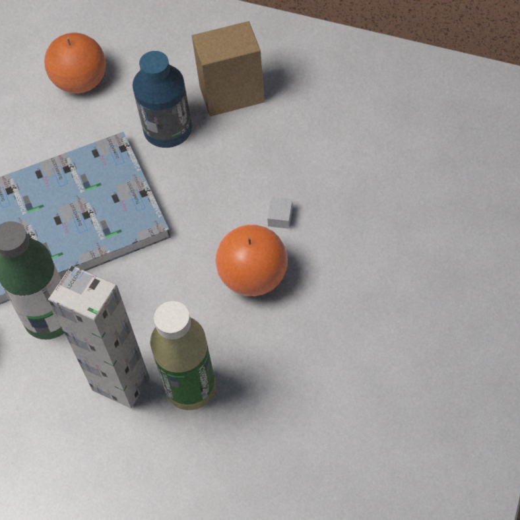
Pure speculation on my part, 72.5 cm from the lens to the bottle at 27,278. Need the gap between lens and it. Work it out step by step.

True span ≈ 5.0 cm
Edge pixels: (5, 292), (55, 267)
Apparent span = √((55 − 5)² + (292 − 267)²) = 56 px
Focal length ≈ 1070 px
Depth = focal length × true span ÷ apparent span = 1070 × 5.0 ÷ 56 = 95.5 cm
